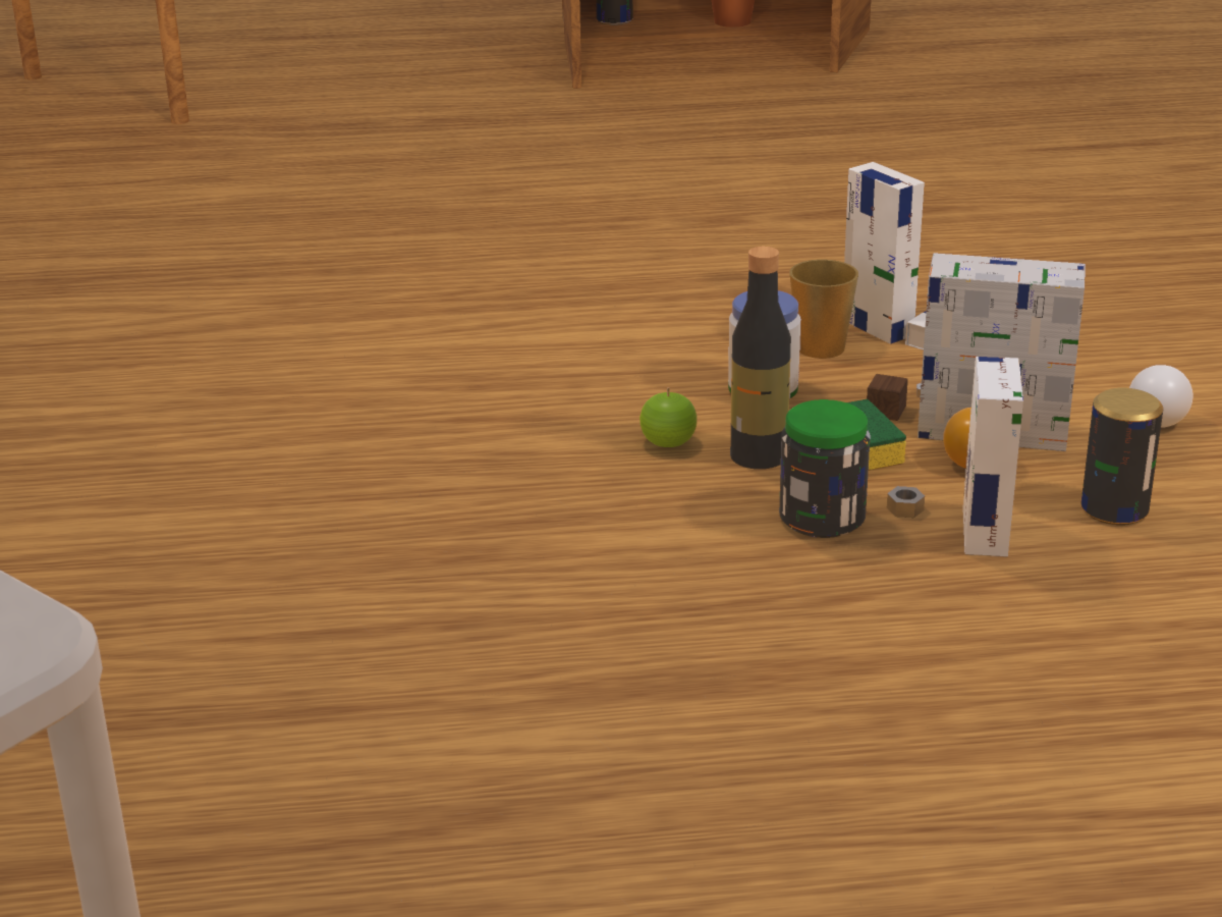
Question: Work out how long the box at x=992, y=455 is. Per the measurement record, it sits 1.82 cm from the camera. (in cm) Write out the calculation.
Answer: 1.82 cm can't be right, so I'll go by the picture.
Depth ≈ 181.6 cm
Opposite edges: (984, 554), (1001, 357)
Span in pixels = √((1001 - 984)² + (554 - 357)²) = 198 px
Focal length ≈ 1910 px
Real span = depth · span in pixels / focal length = 181.6 · 198 / 1910 = 18.8 cm
